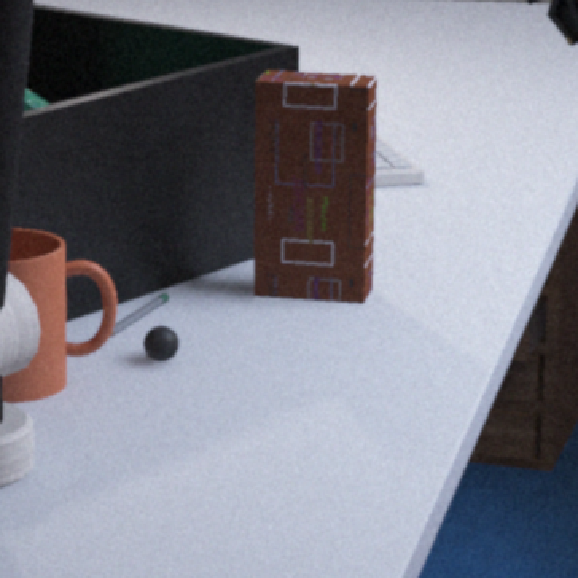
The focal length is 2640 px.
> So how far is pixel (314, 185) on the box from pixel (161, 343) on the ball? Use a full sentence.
Between pixel (314, 185) on the box and pixel (161, 343) on the ball, the distance is 0.21 meters.
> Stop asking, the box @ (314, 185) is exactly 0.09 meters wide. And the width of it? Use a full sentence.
The box @ (314, 185) has a width of 0.09 meters.
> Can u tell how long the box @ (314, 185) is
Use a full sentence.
The longest visible dimension of the box @ (314, 185) is 0.17 meters.
